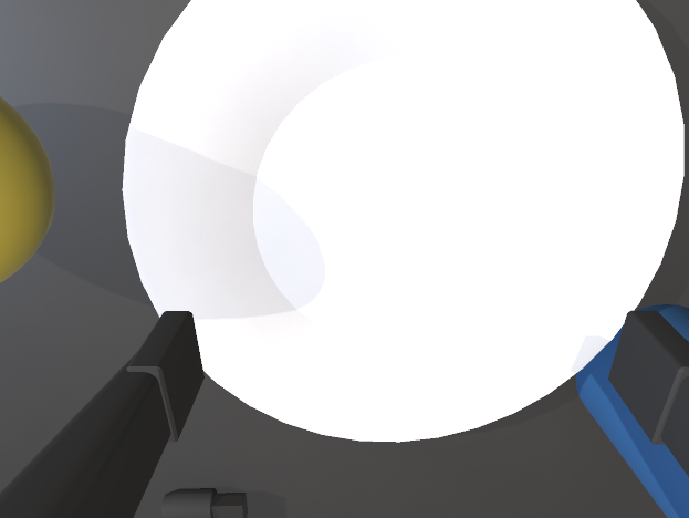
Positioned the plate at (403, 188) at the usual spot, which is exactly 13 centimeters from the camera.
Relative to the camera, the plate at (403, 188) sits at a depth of 13 centimeters.
